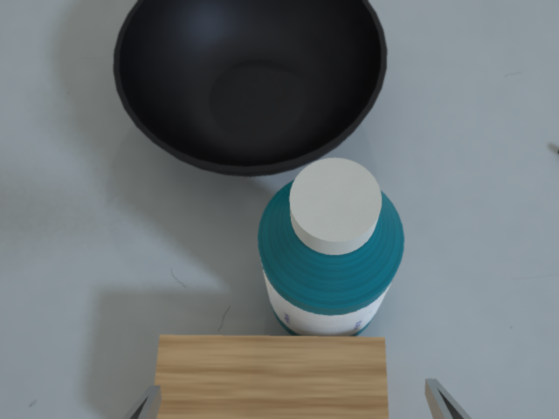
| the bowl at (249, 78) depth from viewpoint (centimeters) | 33.9 |
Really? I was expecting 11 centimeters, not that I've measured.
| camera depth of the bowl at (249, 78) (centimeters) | 33.9 |
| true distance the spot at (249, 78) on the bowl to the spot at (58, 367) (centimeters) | 18.7 |
